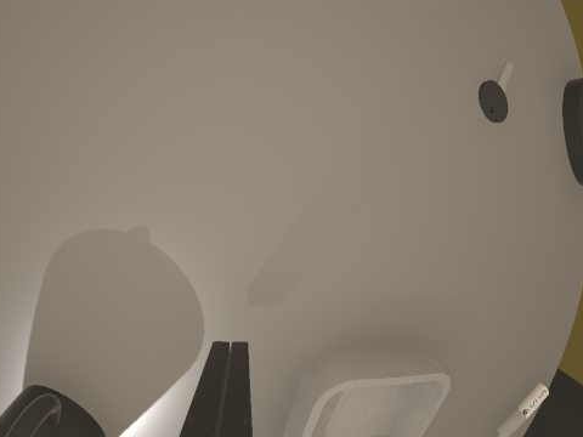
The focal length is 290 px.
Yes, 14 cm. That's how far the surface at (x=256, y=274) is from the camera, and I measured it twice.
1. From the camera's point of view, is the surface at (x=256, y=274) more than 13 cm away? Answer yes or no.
yes
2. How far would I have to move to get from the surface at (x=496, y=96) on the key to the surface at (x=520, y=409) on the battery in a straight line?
32 cm
